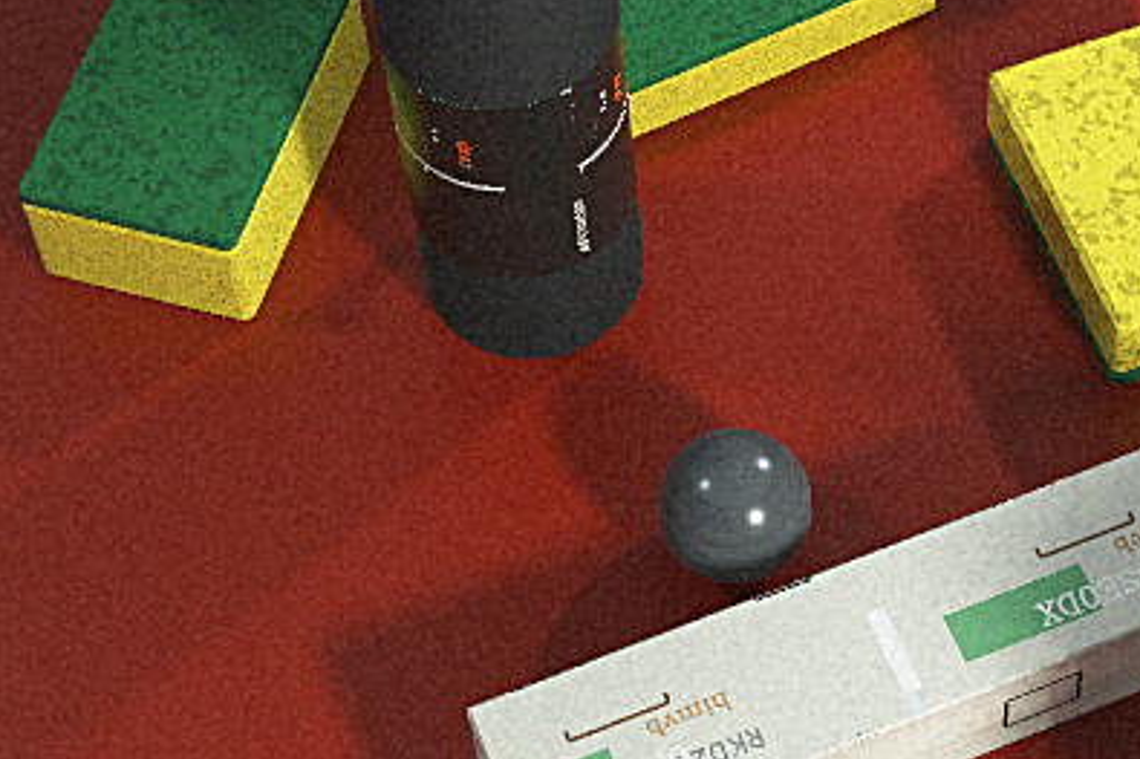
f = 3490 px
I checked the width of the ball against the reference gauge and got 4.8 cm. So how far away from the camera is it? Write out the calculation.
Real size ≈ 4.8 cm (as stated)
Edges: (659, 505), (809, 505)
Size in the image = 809 - 659 = 150 px
Distance = focal length · real size / size in the image = 3490 · 4.8 / 150 = 111.7 cm
